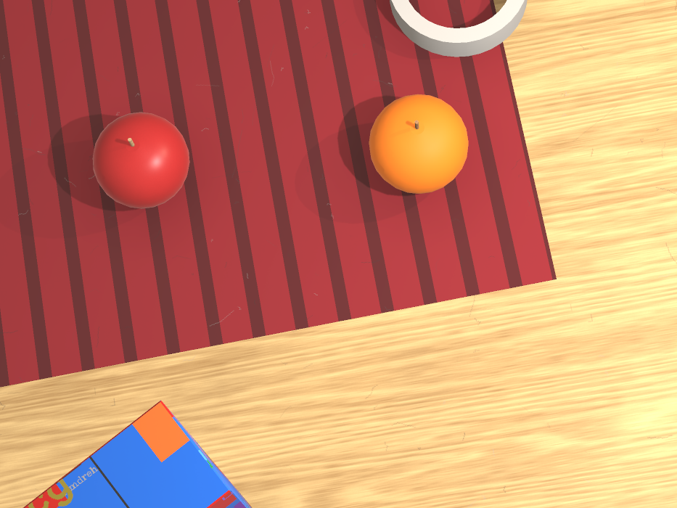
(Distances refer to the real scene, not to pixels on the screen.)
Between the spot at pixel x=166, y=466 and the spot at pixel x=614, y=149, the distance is 49 centimetres.
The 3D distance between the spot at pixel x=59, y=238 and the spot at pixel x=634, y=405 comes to 40.5 centimetres.
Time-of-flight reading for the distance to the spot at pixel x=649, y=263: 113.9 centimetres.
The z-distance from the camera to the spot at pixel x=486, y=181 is 116.4 centimetres.
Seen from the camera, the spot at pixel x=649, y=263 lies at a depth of 113.9 centimetres.
